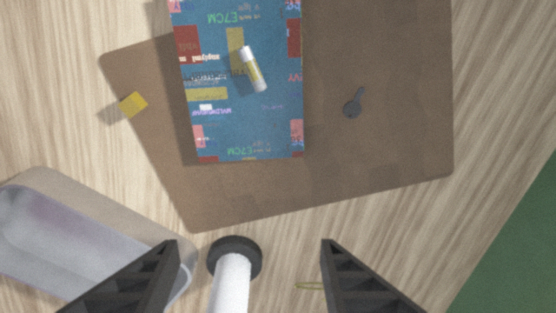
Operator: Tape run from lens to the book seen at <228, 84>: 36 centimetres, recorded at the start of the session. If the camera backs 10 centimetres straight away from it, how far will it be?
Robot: 46 centimetres.
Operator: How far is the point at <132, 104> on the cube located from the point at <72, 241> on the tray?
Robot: 27.8 centimetres.
